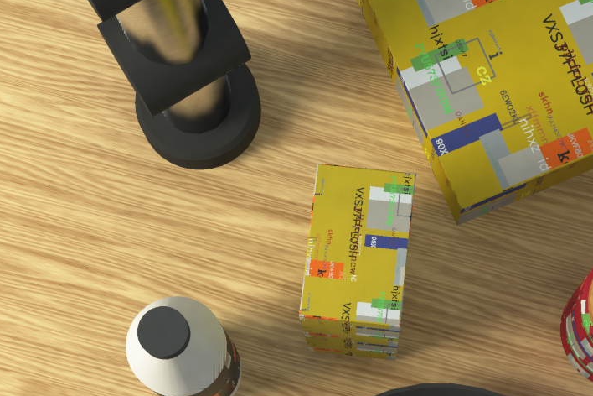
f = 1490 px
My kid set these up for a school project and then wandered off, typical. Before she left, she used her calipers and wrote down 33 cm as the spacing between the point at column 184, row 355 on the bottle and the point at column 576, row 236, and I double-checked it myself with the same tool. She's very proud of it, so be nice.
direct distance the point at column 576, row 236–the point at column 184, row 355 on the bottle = 33 cm.
